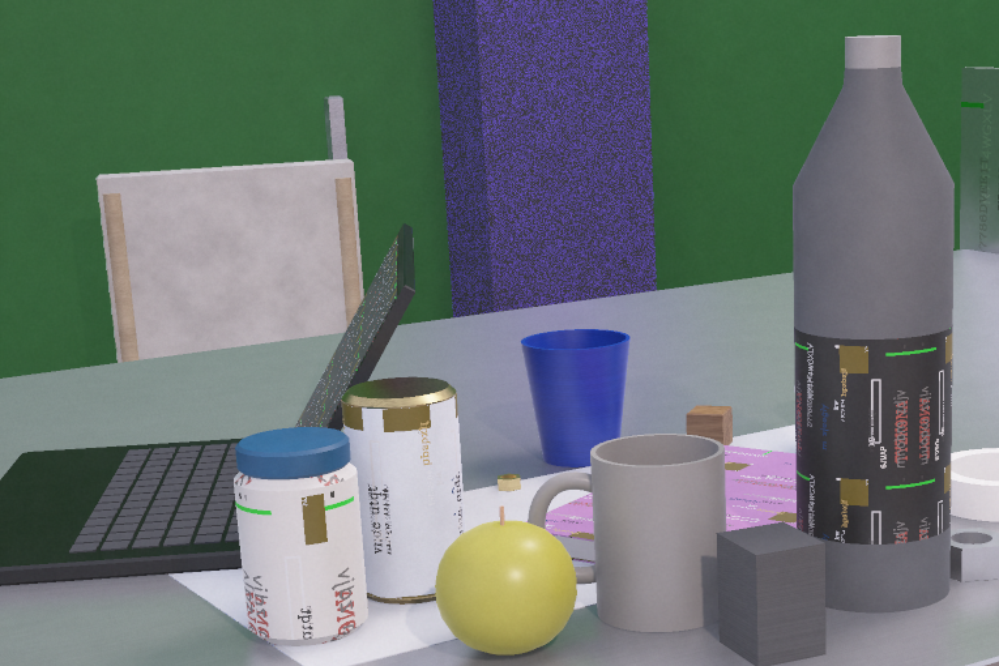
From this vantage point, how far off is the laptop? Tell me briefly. The depth is 1293 mm.
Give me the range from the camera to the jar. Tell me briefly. The jar sits about 977 mm away.
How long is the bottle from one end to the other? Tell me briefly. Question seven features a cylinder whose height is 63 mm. Around 312 mm, longest side.
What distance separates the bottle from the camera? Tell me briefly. Its depth is about 981 mm.
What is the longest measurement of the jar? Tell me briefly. It measures roughly 118 mm.
